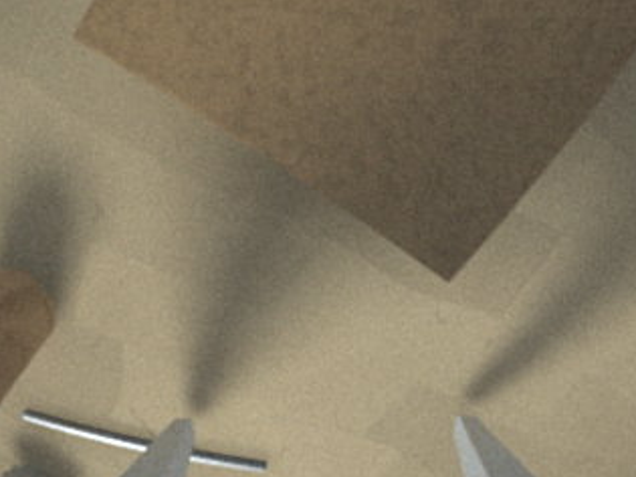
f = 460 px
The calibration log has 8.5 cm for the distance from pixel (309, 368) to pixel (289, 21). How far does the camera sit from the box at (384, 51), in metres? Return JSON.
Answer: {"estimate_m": 0.055}
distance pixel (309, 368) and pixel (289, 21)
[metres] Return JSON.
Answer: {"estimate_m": 0.085}
